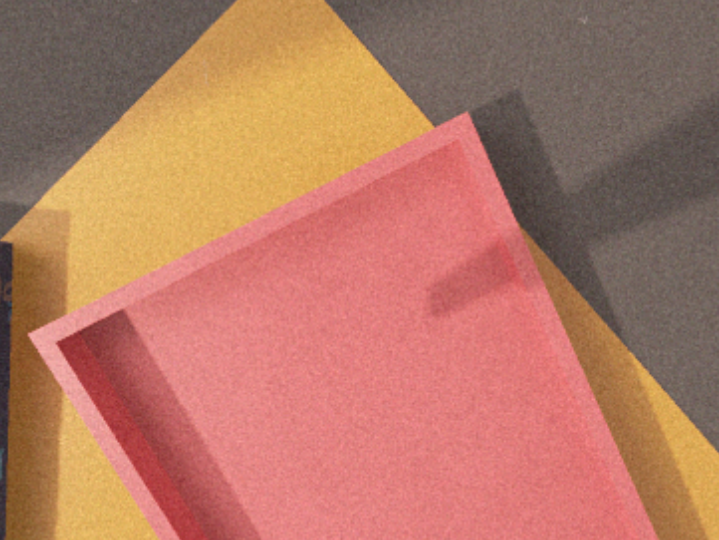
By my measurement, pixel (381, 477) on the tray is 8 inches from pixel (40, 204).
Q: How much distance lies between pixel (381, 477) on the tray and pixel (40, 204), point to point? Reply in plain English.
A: The direct distance between pixel (381, 477) on the tray and pixel (40, 204) works out to 8 inches.
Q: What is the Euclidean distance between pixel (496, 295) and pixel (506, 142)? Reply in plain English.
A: The segment joining pixel (496, 295) and pixel (506, 142) has a length of 2.8 inches.
